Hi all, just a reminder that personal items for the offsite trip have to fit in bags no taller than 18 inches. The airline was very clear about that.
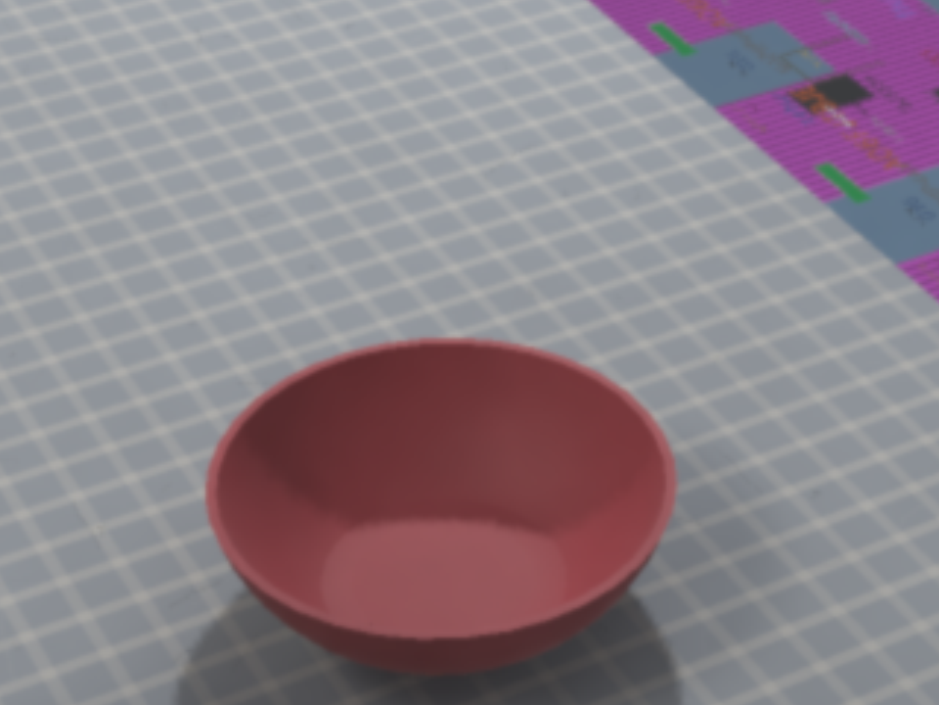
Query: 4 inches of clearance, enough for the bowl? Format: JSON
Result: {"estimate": false}
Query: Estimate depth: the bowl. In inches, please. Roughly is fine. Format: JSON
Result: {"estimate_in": 32}
